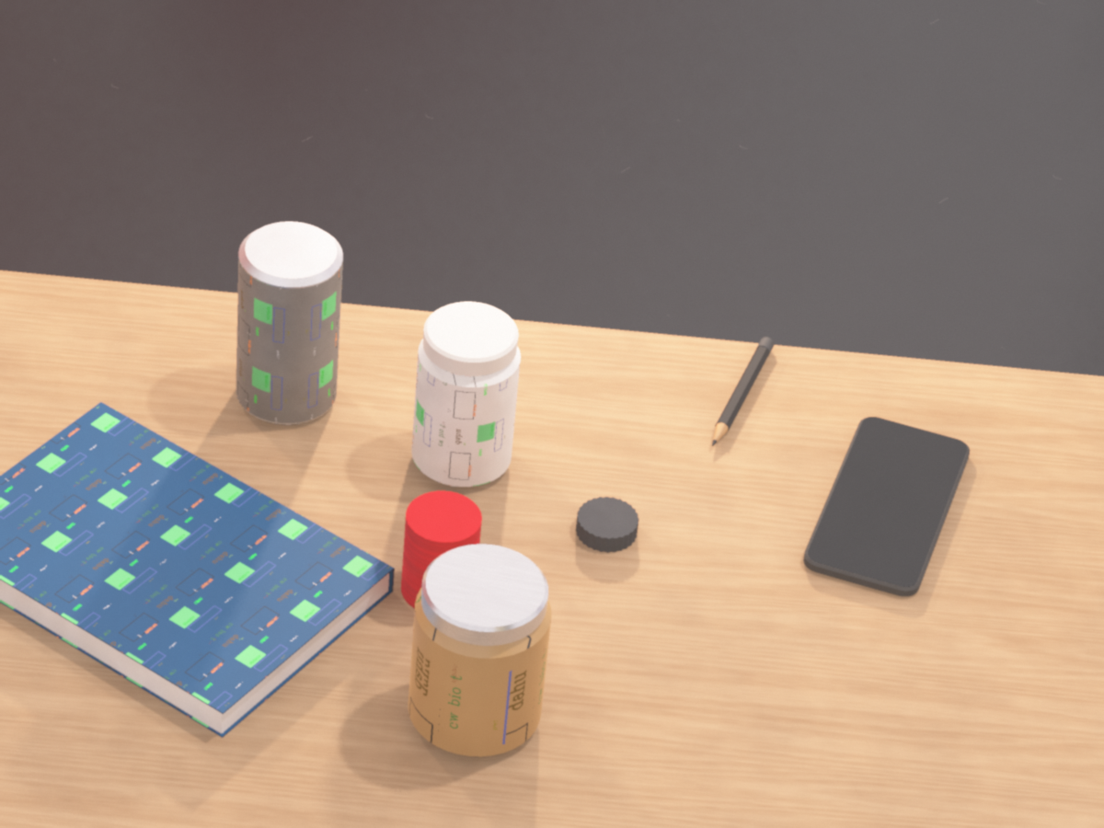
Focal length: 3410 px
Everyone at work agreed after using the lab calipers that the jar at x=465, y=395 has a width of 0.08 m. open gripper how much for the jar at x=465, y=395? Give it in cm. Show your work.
Actual size ≈ 8.0 cm, as given
So the width is 8.0 cm.
